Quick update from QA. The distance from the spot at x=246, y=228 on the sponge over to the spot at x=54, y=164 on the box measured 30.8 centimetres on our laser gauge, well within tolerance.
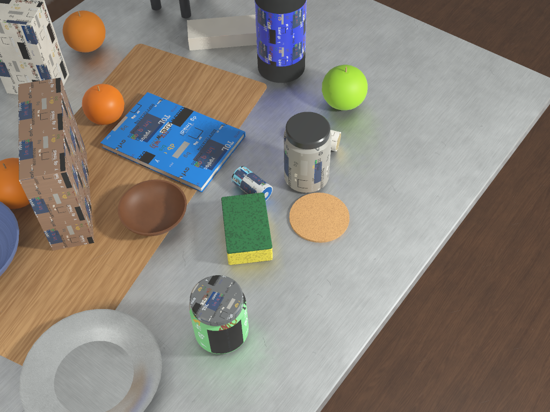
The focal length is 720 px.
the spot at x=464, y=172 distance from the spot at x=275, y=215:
34.2 centimetres.
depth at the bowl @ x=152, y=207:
120.8 centimetres.
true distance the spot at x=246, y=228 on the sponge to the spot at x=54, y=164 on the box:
30.8 centimetres.
